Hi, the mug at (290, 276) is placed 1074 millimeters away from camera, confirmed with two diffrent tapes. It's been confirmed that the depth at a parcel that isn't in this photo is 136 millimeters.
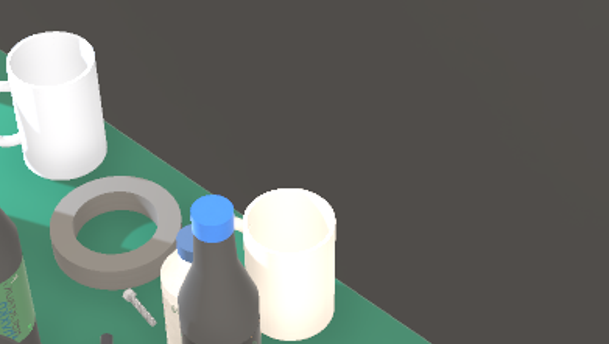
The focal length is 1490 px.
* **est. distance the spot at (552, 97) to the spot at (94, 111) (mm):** 405
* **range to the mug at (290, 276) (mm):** 1074
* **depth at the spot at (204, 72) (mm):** 1706
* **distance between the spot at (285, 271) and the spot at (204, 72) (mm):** 669
